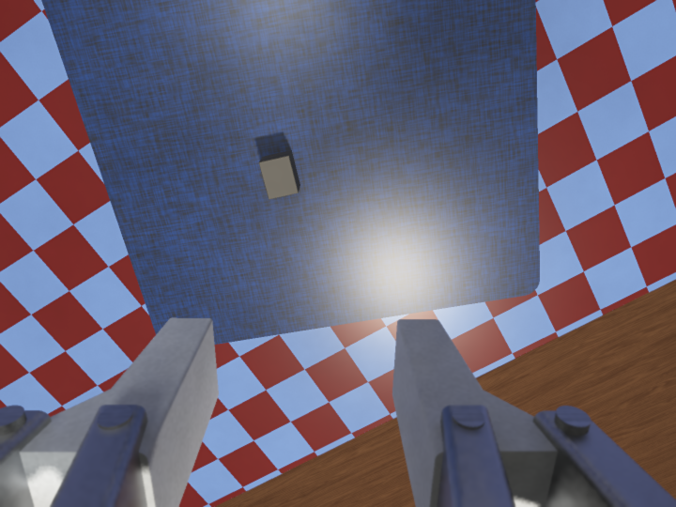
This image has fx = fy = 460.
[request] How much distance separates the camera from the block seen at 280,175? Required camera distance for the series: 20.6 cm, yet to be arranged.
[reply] It's about 32 cm away.
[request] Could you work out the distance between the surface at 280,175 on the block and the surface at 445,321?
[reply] Just about 18.8 cm.
